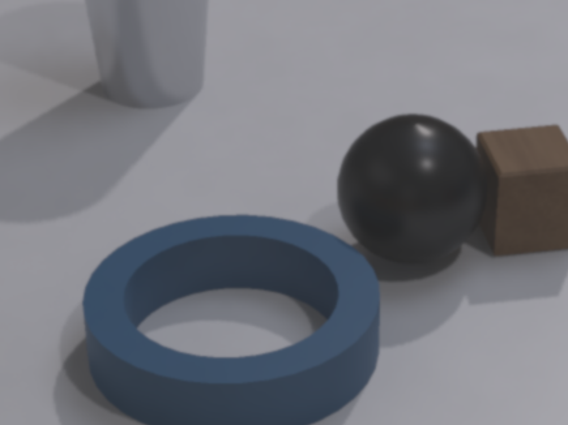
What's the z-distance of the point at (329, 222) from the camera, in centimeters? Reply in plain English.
Looks like 68.1 centimetres.
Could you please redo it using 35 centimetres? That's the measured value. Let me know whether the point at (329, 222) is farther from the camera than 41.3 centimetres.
No
